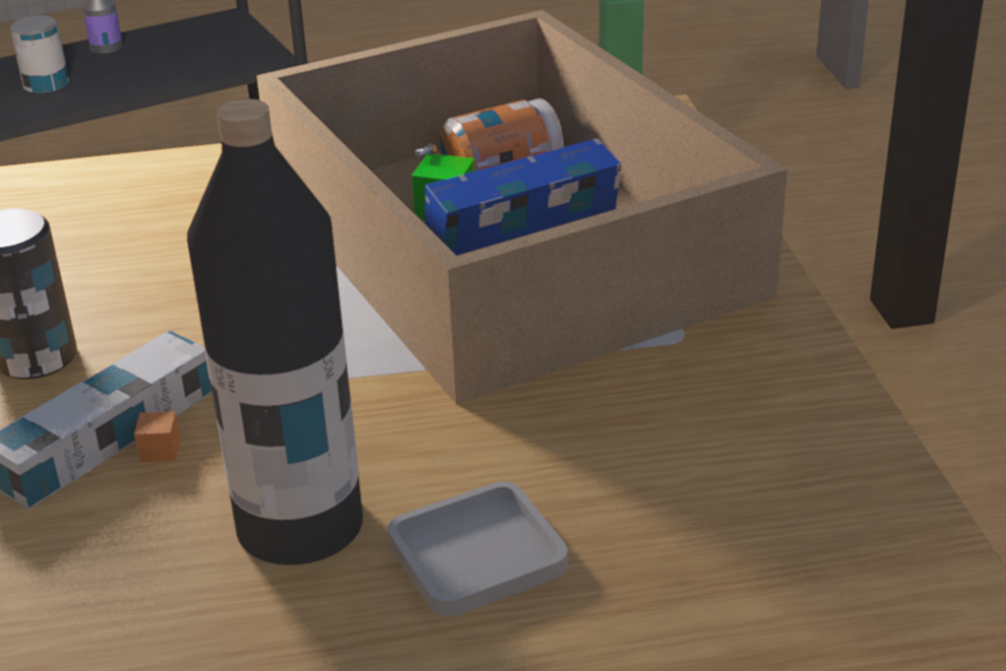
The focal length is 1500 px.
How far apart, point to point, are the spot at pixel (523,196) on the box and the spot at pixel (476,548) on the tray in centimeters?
34
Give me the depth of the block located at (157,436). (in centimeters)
108
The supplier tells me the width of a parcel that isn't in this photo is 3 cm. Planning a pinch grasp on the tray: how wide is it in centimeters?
10
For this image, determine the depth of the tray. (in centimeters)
100
